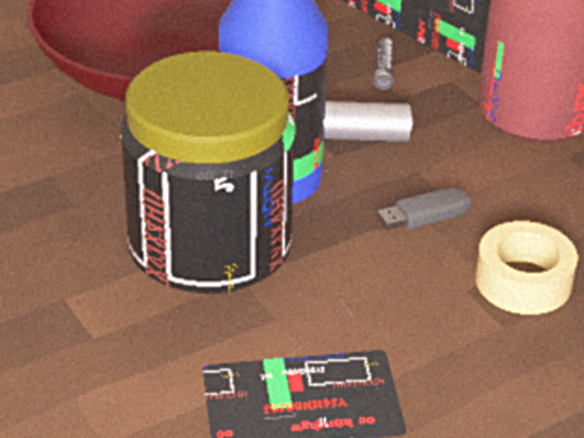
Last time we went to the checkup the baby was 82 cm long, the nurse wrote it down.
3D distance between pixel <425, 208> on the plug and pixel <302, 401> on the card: 14.6 cm
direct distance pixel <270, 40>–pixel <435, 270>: 14.2 cm
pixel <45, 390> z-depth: 64.3 cm
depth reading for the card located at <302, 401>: 63.8 cm
